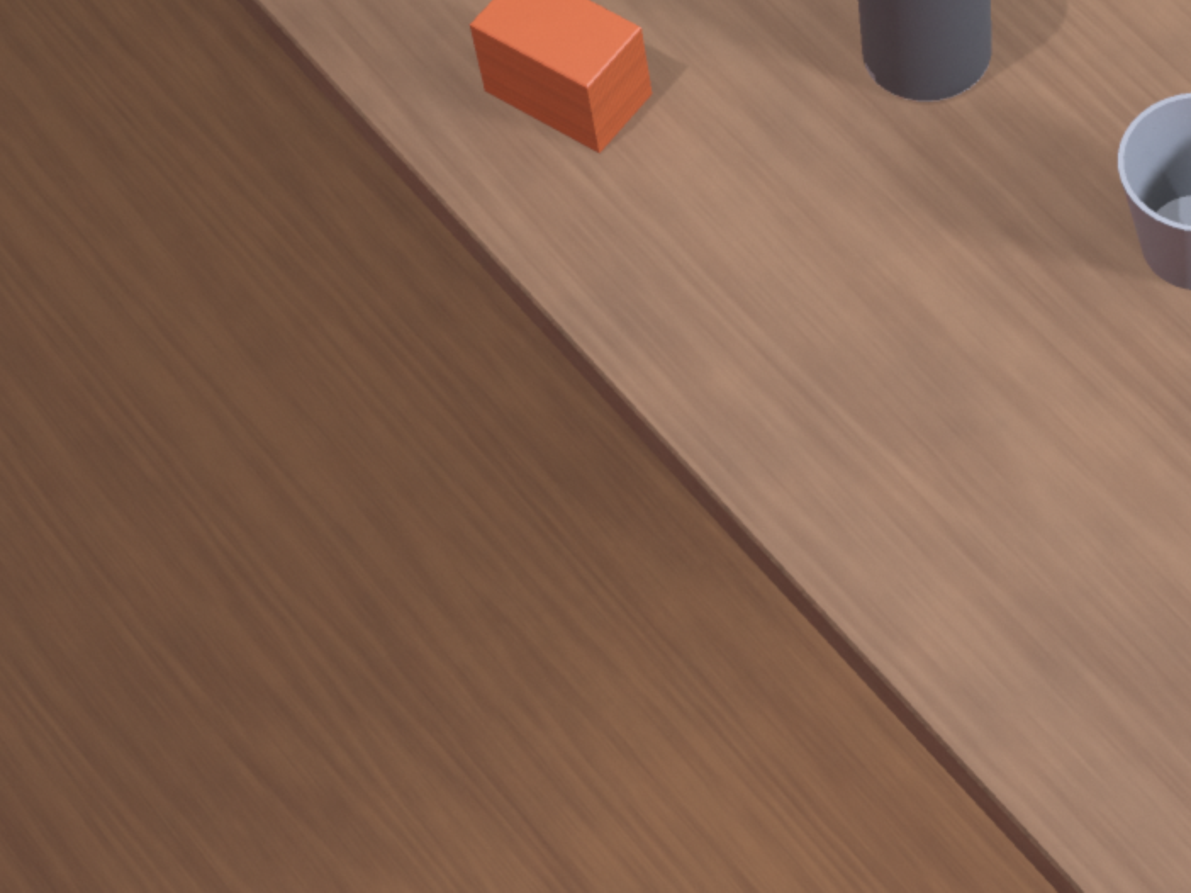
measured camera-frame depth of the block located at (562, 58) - 6.2ft
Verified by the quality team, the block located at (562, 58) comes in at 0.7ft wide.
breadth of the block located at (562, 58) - 0.7ft
